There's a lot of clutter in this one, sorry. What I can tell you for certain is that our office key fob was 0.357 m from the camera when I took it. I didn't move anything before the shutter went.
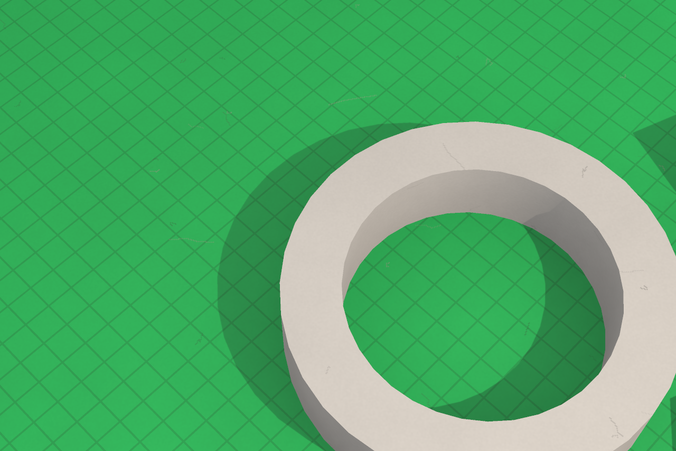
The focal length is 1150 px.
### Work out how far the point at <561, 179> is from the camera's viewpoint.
roughly 0.327 m

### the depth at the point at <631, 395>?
roughly 0.294 m

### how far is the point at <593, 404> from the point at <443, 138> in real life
roughly 0.089 m

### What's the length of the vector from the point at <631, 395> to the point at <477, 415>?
roughly 0.044 m

